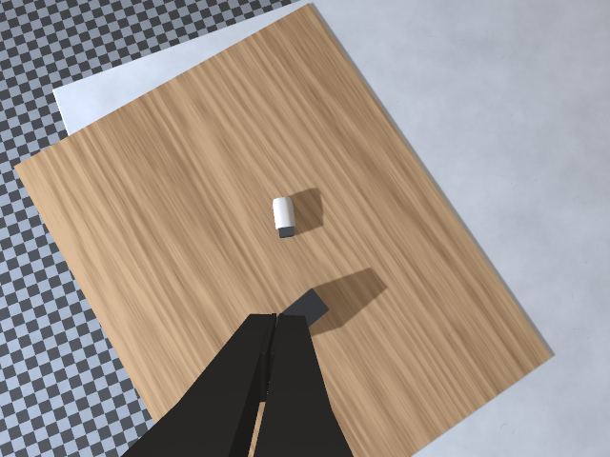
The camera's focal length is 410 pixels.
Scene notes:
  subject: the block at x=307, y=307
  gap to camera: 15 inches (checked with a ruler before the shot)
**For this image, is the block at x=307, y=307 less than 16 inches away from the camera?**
yes

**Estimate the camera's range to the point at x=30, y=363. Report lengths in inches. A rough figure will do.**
approx. 47 inches

